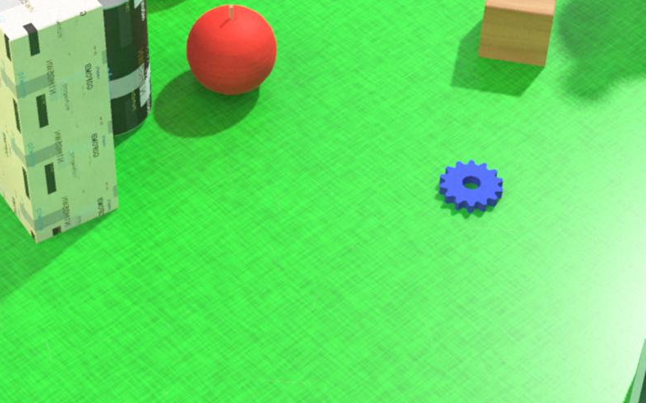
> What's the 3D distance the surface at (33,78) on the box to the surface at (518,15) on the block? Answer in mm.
A string stretched from the surface at (33,78) on the box to the surface at (518,15) on the block would measure 372 mm.
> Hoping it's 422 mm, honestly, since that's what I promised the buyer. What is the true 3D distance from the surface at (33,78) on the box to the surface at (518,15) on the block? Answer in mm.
The surface at (33,78) on the box and the surface at (518,15) on the block are 372 mm apart.
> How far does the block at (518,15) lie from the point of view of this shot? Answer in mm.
Relative to the camera, the block at (518,15) sits at a depth of 1227 mm.
